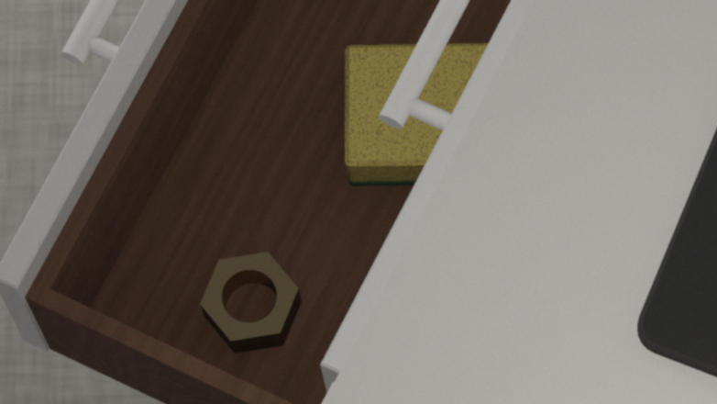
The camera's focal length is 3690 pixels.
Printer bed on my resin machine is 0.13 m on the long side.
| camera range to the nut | 1.66 m |
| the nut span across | 0.04 m |
